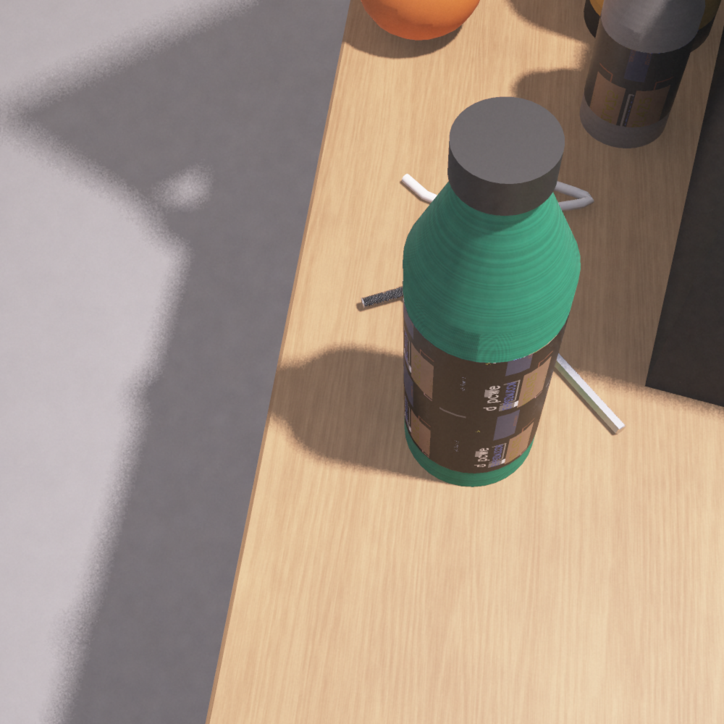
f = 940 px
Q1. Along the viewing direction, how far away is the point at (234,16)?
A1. 1644 mm

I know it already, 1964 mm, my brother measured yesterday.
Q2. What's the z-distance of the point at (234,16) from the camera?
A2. 1964 mm

